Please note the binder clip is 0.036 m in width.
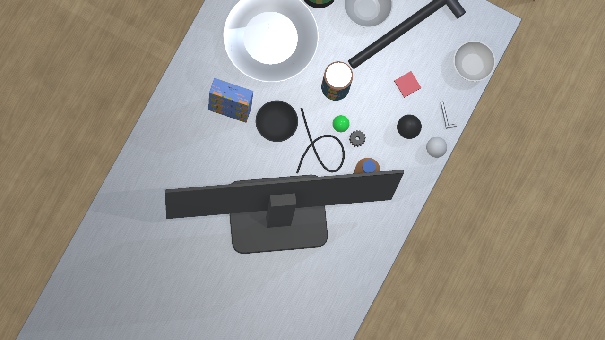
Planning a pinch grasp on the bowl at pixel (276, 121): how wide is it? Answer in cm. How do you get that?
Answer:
Depth ≈ 543.3 cm
Edges: (255, 121), (298, 121)
Size in pixels = 298 − 255 = 43 px
Focal length ≈ 2360 px
True size = depth × size in pixels / focal length = 543.3 × 43 / 2360 = 9.9 cm
